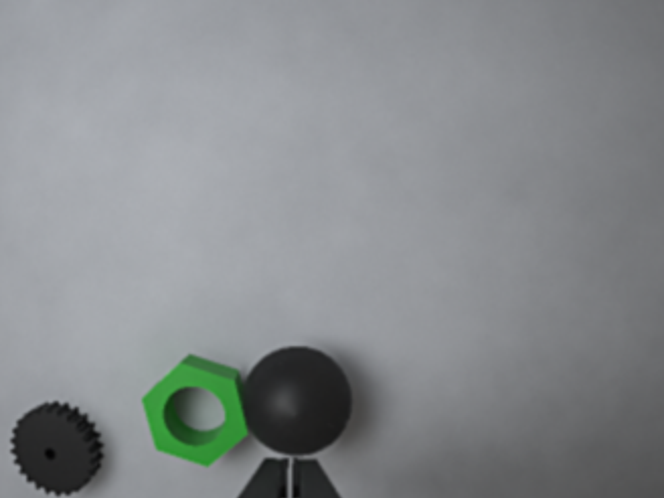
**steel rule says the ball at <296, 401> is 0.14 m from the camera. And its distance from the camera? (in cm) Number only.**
14

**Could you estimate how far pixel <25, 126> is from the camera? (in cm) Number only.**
16.6

